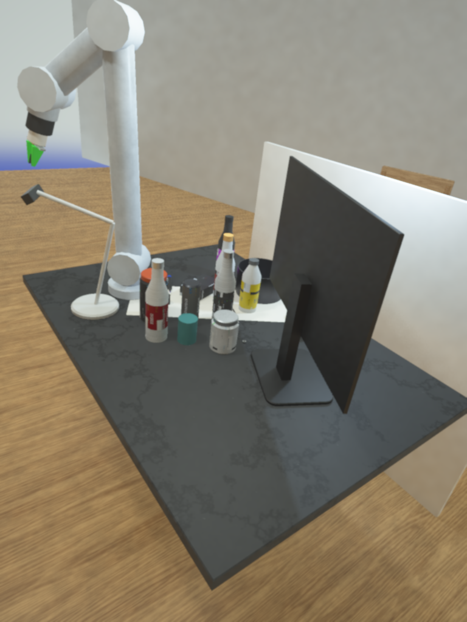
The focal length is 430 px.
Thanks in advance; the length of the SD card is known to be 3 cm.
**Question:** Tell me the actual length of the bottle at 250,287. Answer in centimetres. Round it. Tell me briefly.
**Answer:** Roughly 18 cm.

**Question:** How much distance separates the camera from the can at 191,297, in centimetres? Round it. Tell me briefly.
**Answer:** The can at 191,297 sits about 120 cm away.

